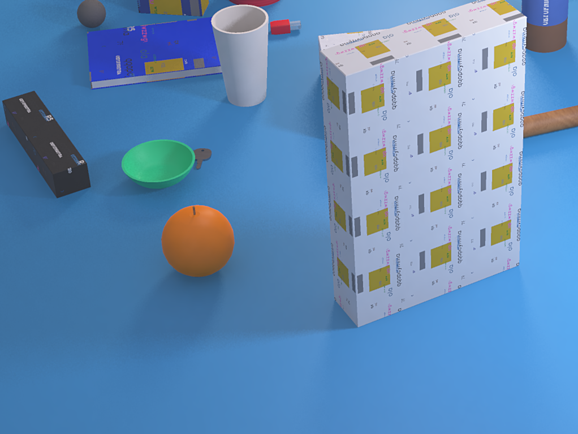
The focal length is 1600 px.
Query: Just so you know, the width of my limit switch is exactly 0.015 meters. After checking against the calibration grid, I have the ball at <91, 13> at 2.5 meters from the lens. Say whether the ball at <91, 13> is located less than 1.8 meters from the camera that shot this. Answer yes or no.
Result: No
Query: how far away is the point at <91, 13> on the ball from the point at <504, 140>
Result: 0.9 meters
